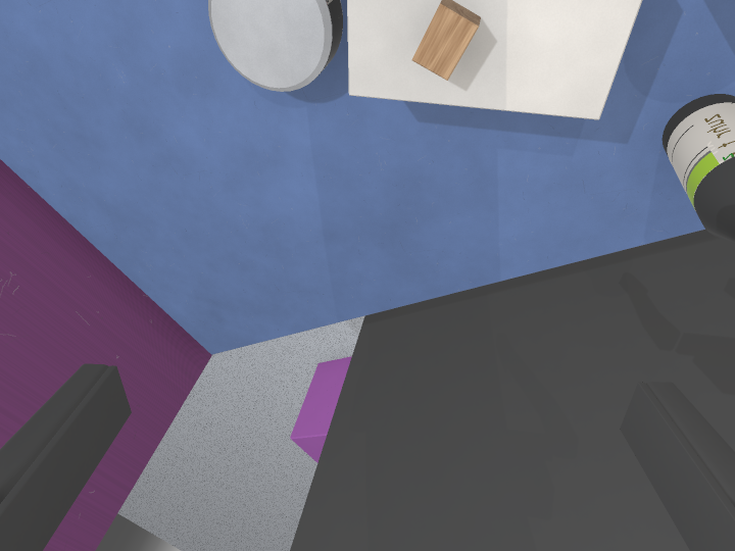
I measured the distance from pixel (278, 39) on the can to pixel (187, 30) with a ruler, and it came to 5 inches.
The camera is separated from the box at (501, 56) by 13 inches.
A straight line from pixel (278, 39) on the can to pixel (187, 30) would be 5 inches long.
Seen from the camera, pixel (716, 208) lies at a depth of 13 inches.
